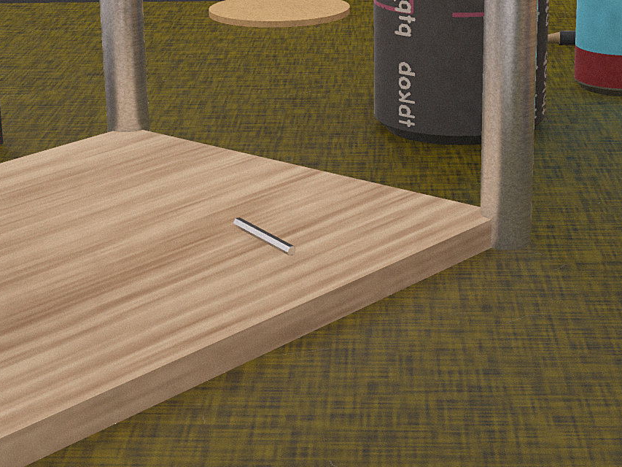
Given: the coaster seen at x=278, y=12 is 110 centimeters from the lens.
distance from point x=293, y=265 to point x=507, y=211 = 10 centimeters
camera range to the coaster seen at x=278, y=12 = 110 centimeters
